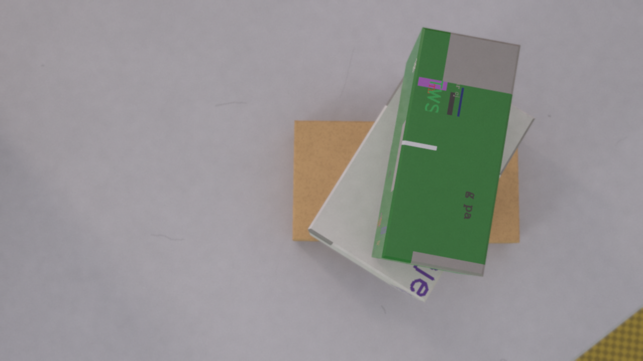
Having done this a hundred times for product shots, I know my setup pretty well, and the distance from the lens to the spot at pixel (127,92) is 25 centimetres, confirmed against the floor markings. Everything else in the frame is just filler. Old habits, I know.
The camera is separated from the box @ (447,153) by 15 centimetres.
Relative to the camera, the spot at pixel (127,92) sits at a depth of 25 centimetres.
